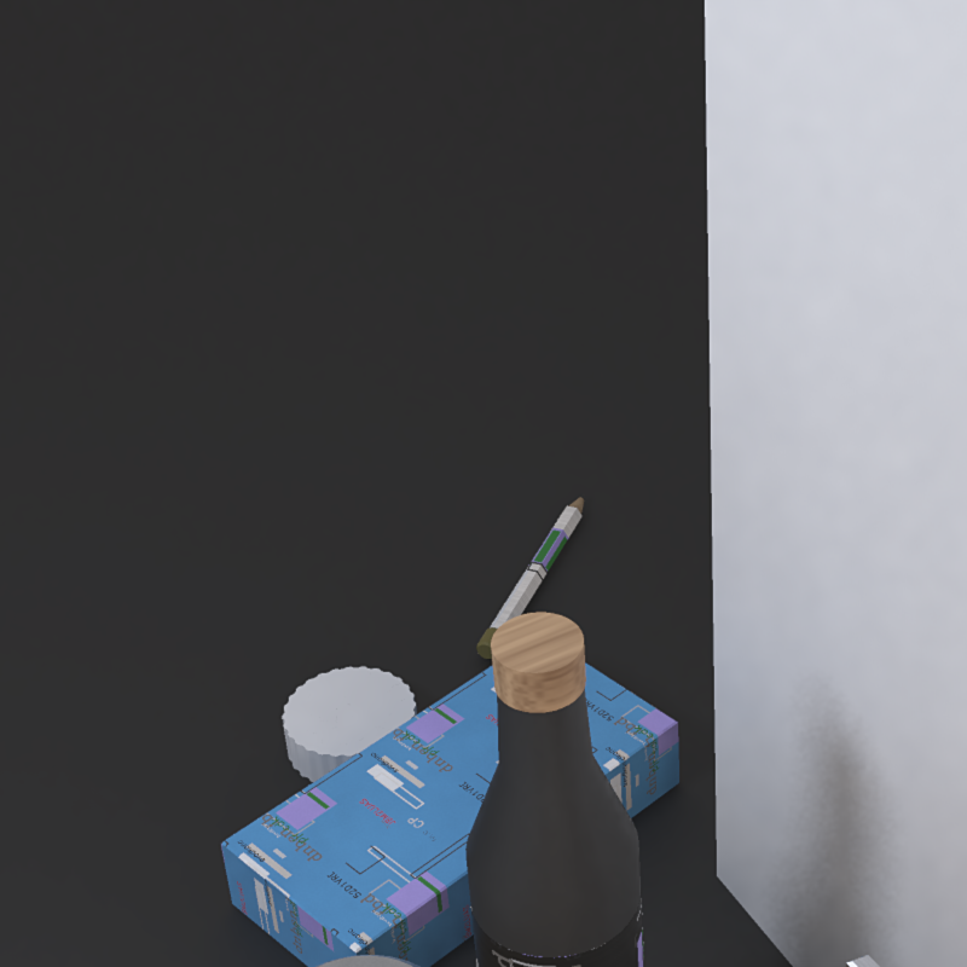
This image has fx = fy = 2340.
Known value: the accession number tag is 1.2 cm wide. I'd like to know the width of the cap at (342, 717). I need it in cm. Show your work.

Distance ≈ 104.4 cm
Endpoints: (286, 747), (393, 677)
Apparent size = √((393 - 286)² + (747 - 677)²) = 128 px
Actual size = distance × apparent size / focal length = 104.4 × 128 / 2340 = 5.7 cm
